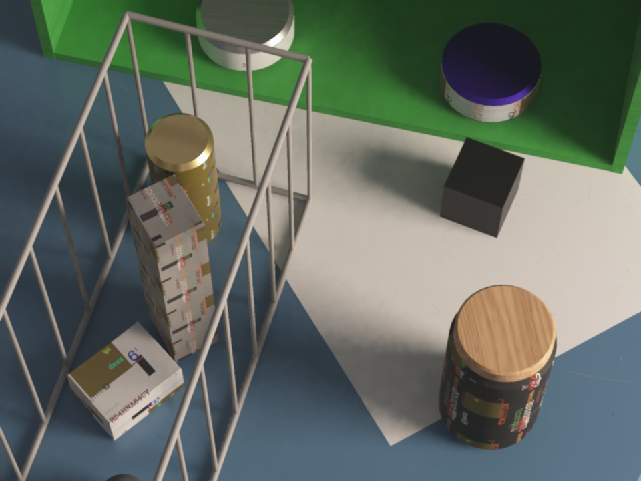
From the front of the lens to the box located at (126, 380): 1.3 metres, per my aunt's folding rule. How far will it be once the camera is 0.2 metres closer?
1.1 metres

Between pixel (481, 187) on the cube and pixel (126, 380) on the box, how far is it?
0.3 metres

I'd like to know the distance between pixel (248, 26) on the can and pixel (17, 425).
0.4 metres

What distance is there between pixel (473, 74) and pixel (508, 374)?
0.3 metres

